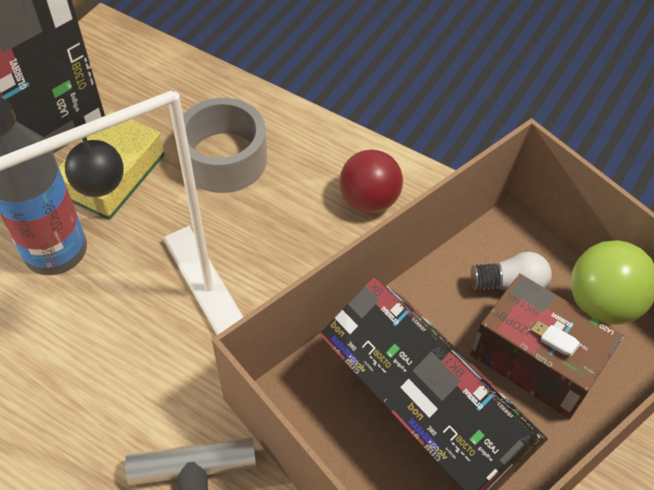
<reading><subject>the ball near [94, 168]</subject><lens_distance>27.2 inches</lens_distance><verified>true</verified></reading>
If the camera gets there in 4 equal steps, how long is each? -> 6.8 inches
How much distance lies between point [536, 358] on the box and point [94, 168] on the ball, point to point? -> 18.2 inches
